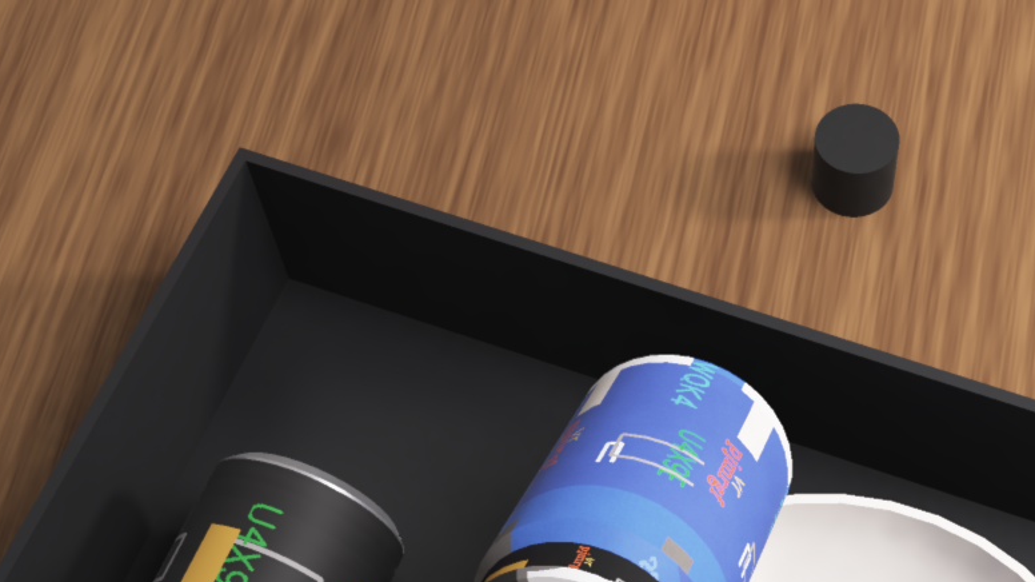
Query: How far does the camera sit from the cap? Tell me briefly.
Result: Seen from the camera, the cap lies at a depth of 70.9 centimetres.
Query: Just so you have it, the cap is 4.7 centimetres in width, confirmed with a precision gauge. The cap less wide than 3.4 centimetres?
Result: no
